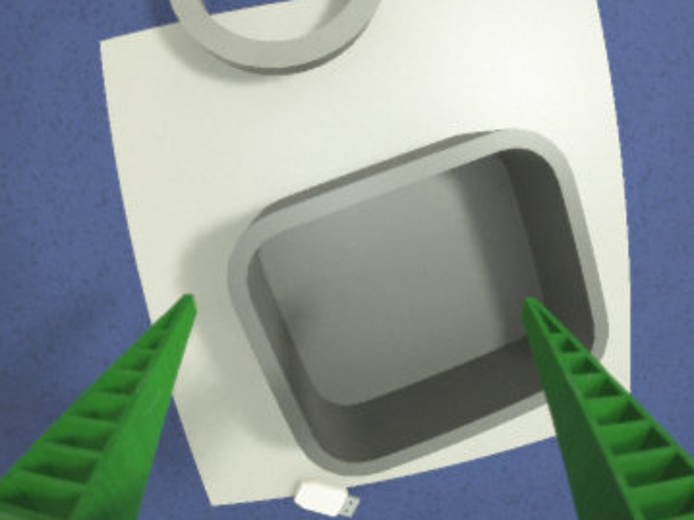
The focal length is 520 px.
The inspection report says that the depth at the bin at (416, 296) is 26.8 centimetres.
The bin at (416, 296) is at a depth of 26.8 centimetres.
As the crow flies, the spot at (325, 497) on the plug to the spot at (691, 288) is 26.3 centimetres.
